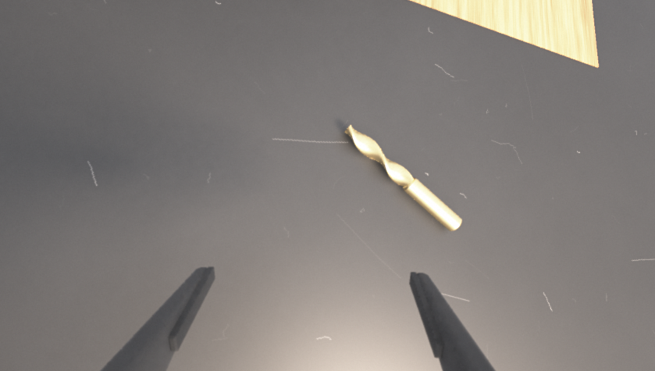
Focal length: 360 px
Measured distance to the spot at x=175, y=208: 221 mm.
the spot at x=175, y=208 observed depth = 221 mm
